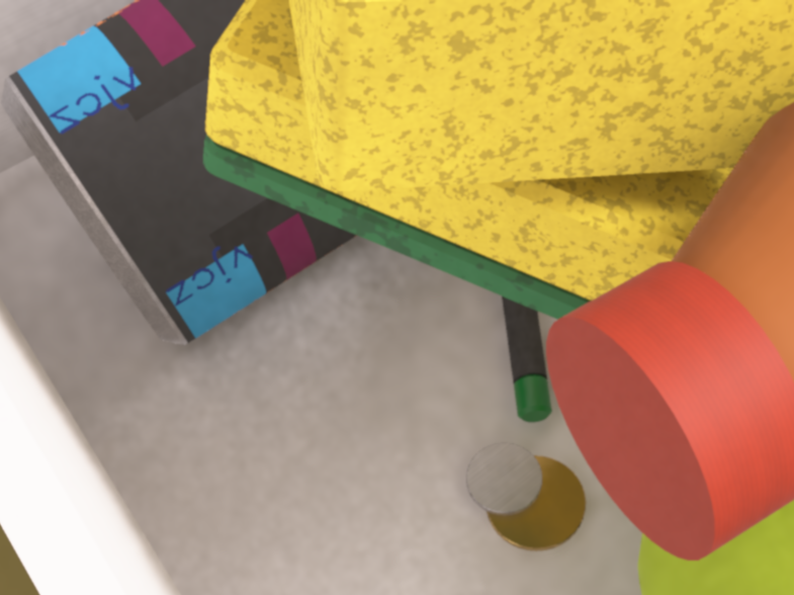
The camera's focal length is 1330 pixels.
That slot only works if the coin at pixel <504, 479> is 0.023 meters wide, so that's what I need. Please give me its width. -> 0.018 meters
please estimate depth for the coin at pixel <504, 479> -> 0.328 meters
